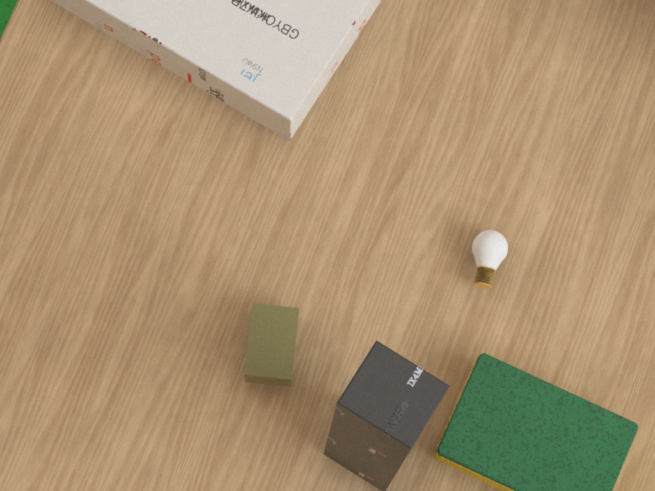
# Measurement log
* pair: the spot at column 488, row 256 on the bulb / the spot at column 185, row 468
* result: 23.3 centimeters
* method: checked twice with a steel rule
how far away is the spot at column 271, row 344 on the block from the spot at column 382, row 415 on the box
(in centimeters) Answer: 18.7cm
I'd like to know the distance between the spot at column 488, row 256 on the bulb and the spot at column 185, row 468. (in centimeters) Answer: 23.3cm
